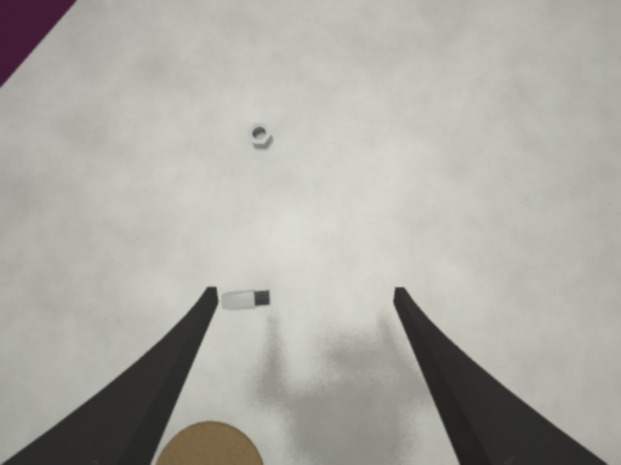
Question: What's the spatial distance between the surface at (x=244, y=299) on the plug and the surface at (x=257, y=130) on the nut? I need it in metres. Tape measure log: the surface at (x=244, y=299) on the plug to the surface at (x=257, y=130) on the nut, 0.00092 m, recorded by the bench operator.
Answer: Roughly 0.153 m. The 0.00092 m figure must have the wrong number or unit.

